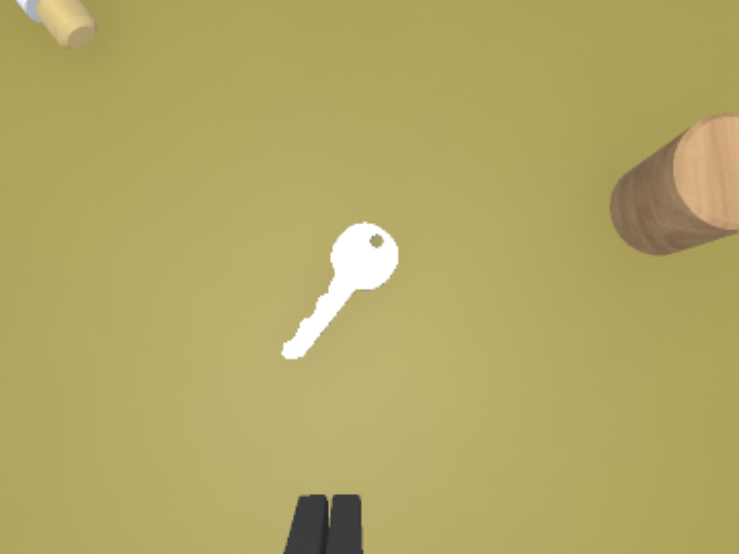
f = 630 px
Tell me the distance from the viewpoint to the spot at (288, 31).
Somewhere near 7.6 inches.
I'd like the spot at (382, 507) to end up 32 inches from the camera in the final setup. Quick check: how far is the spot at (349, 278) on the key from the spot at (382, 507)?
Close to 2.5 inches.
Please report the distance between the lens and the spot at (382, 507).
Looks like 7 inches.
